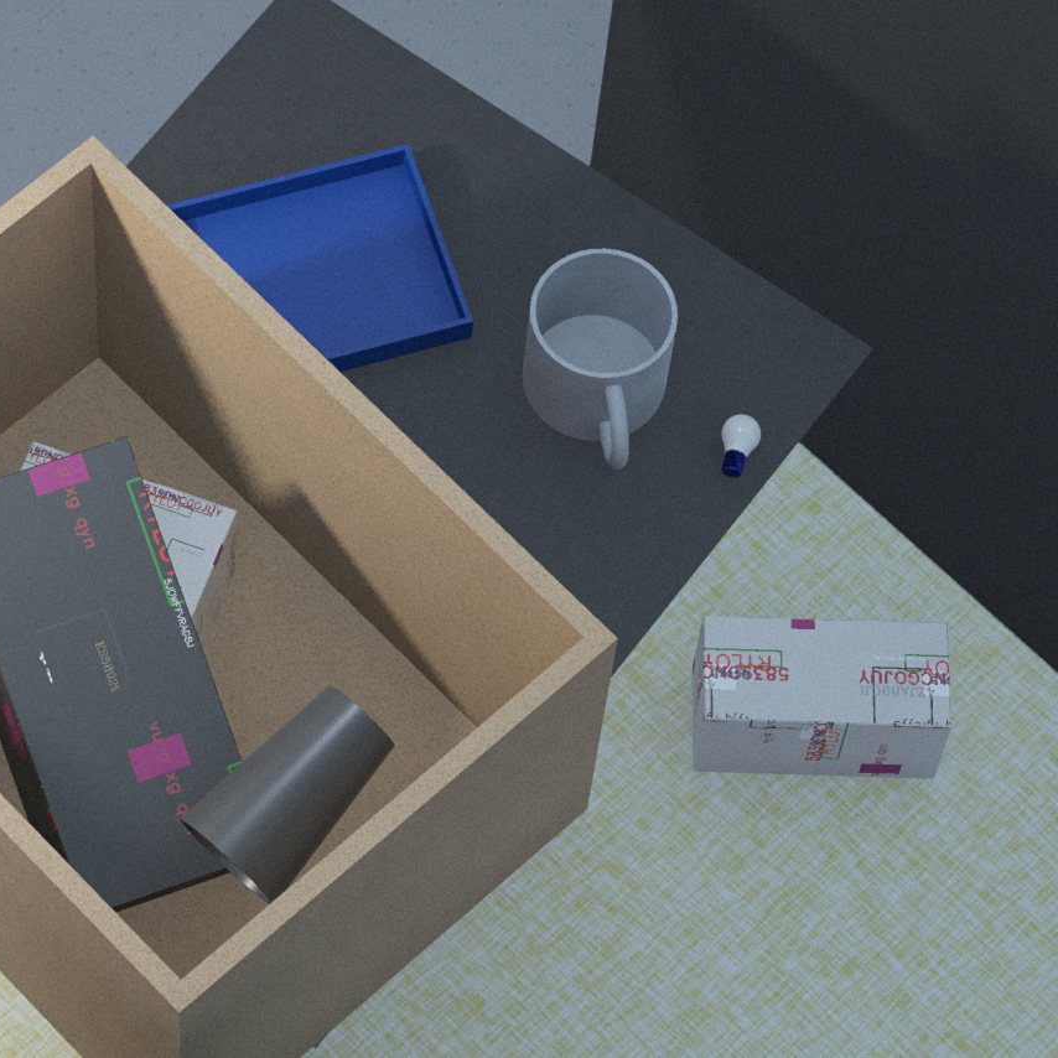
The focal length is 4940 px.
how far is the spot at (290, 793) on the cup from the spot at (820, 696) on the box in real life Around 0.31 meters.
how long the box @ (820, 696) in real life It comes to about 0.14 meters.
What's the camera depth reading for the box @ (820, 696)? I'd estimate 2.66 meters.
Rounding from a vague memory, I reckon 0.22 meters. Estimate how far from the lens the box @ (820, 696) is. 2.66 meters from the camera.
